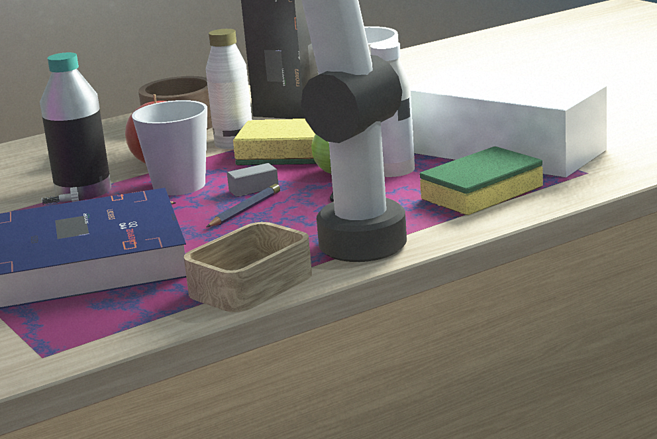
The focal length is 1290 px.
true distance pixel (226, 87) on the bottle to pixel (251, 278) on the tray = 16.9 inches
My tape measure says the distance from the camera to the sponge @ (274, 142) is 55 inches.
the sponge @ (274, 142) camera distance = 55 inches
